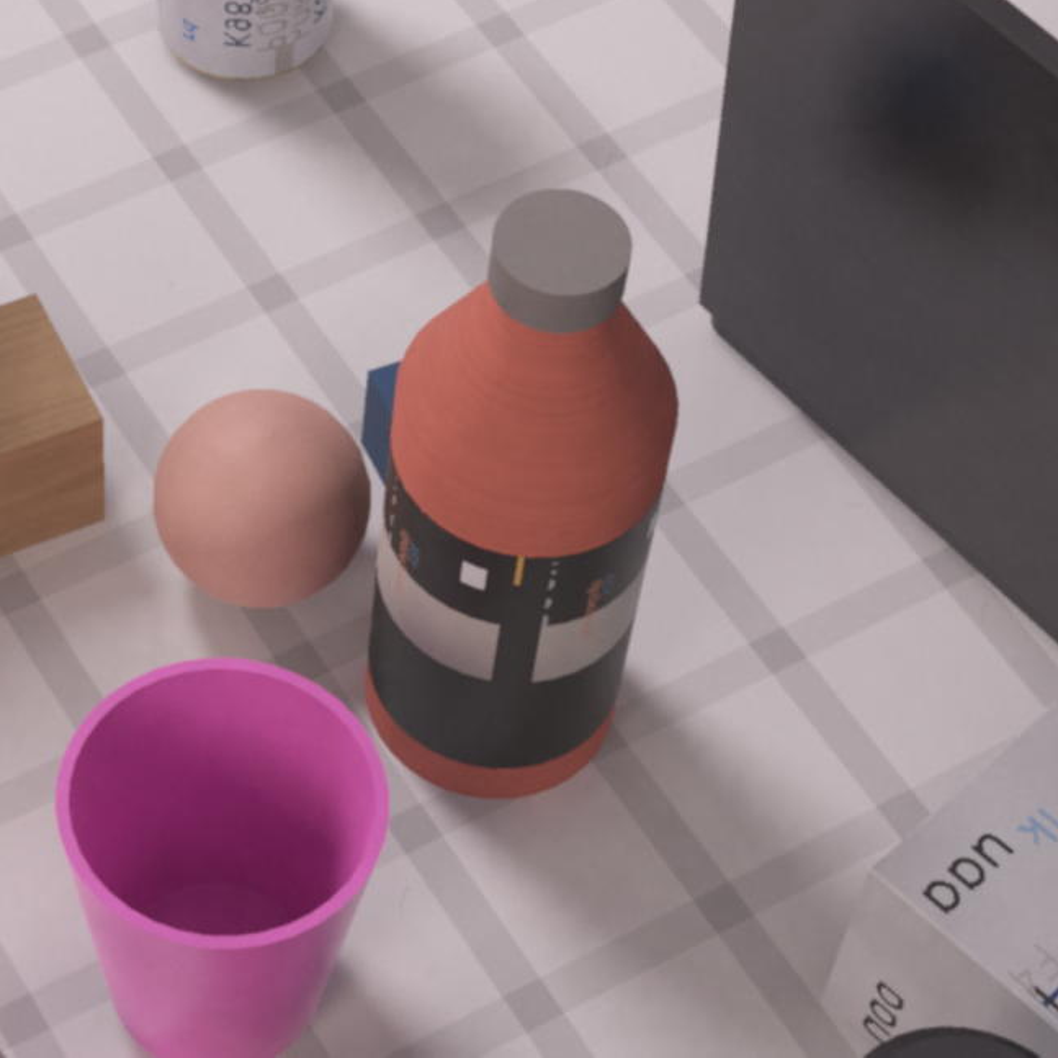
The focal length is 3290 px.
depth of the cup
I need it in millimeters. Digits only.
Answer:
805
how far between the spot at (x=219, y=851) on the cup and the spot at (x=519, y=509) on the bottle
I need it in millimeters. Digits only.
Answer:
129
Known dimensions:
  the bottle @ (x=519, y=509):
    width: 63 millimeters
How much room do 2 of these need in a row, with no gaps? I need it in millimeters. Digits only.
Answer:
126
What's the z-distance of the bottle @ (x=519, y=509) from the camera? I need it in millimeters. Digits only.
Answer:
736
